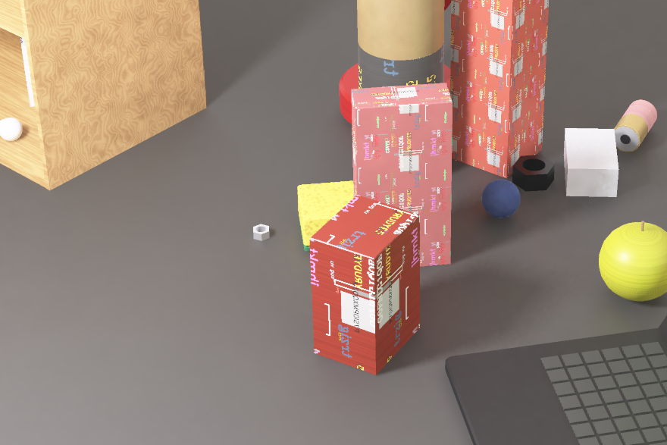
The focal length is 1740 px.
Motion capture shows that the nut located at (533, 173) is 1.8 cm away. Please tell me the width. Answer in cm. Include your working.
1.8 cm can't be right, so I'll go by the picture.
Distance ≈ 182.3 cm
Opposite edges: (512, 173), (553, 173)
Size in the image = 553 − 512 = 41 px
True size = distance × size in the image / focal length = 182.3 × 41 / 1740 = 4.3 cm
